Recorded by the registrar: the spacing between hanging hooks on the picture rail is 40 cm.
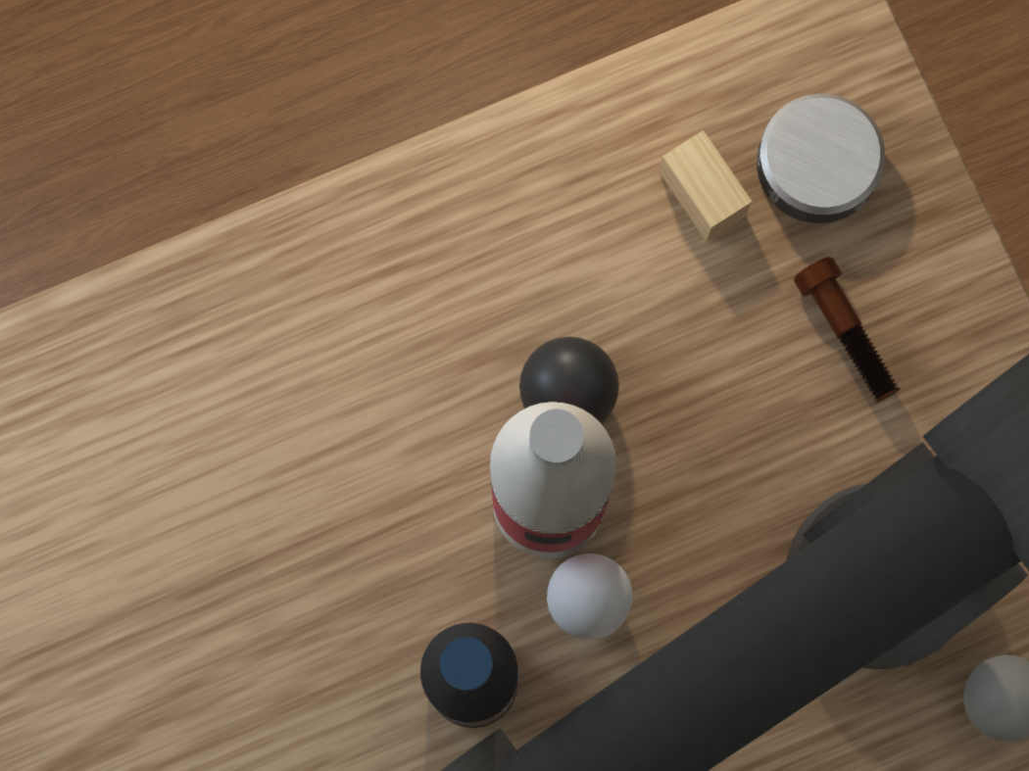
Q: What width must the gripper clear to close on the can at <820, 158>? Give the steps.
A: Distance from the camera: about 161.8 cm
Edges: (764, 130), (875, 185)
Size in pixels = sqrt((875 - 764)^2 + (185 - 130)^2) = 124 px
Focal length: about 2380 px
Physical size = distance from the camera * size in pixels / focal length = 161.8 * 124 / 2380 = 8.4 cm
